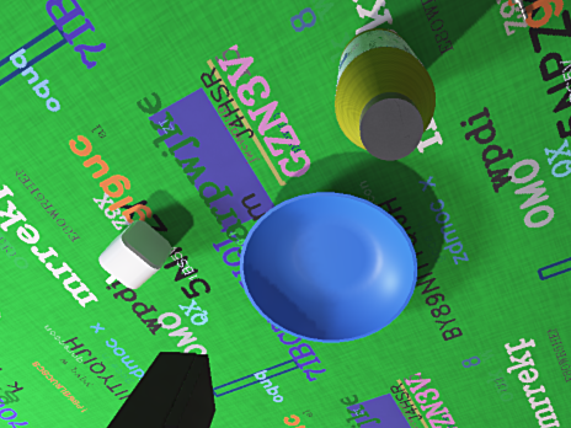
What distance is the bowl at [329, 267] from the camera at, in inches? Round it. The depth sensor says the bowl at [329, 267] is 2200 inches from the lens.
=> I think there's been a mix-up: it looks like 18 inches, not 2200 inches.
